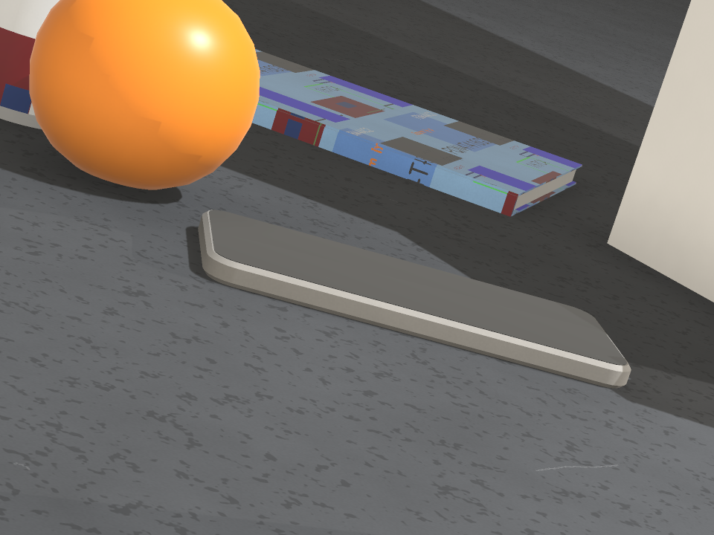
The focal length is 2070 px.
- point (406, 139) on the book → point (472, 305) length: 280 mm
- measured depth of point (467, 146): 1001 mm
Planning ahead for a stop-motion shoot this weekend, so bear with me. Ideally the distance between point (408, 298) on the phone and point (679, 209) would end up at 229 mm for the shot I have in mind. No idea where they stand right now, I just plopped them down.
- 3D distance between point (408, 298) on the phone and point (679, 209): 249 mm
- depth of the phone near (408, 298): 680 mm
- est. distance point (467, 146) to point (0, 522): 602 mm
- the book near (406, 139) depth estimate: 968 mm
